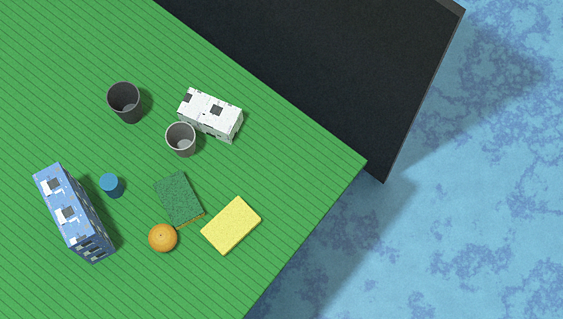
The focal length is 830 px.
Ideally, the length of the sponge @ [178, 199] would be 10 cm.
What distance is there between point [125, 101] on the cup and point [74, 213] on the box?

36 cm

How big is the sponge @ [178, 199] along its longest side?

11 cm

